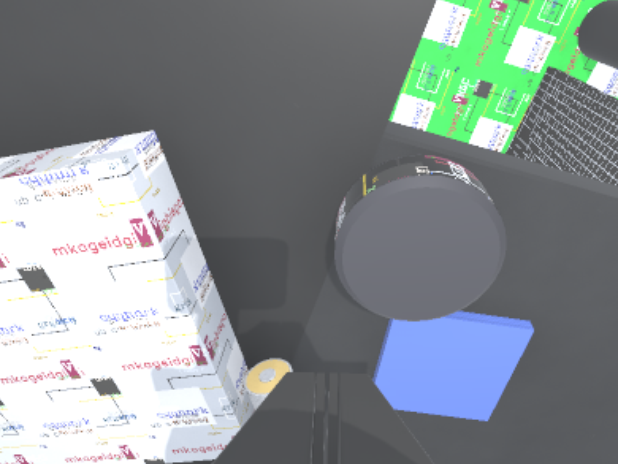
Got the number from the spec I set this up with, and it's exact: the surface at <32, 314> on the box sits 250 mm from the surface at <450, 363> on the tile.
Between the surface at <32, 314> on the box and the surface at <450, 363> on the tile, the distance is 250 mm.
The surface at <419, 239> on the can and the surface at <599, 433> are 249 mm apart.
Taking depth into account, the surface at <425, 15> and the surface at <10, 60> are 194 mm apart.
